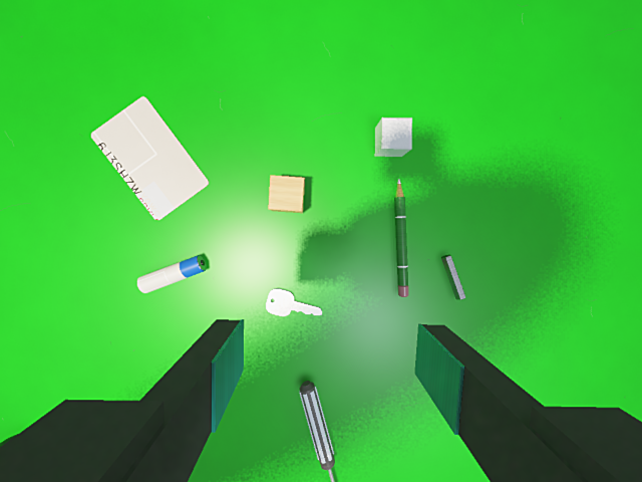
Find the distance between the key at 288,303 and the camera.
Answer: roughly 22 centimeters
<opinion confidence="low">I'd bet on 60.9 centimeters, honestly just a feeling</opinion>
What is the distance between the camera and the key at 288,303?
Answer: roughly 22 centimeters
